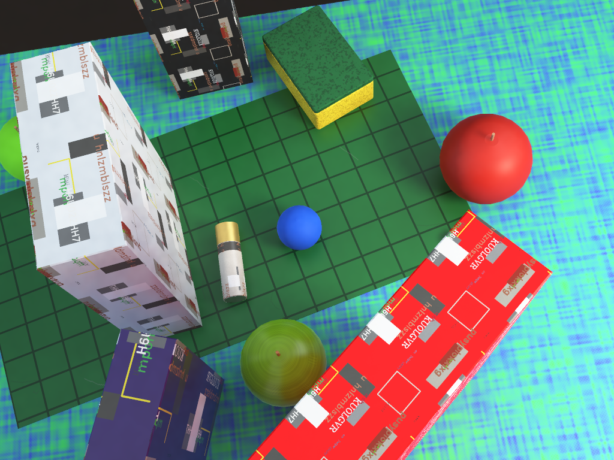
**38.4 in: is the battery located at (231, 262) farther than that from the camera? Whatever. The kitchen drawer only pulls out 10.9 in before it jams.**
nope

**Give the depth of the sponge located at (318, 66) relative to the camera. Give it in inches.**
Looks like 27.6 in.

